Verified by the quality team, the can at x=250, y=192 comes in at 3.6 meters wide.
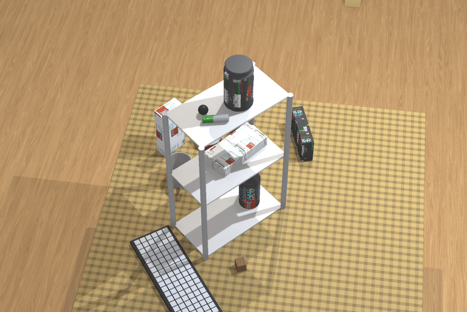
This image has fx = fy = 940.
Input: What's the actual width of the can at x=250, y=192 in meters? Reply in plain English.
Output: That 3.6 meters doesn't fit this picture. I'd estimate 0.06 meters.
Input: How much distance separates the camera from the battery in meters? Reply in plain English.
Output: About 2.51 meters.
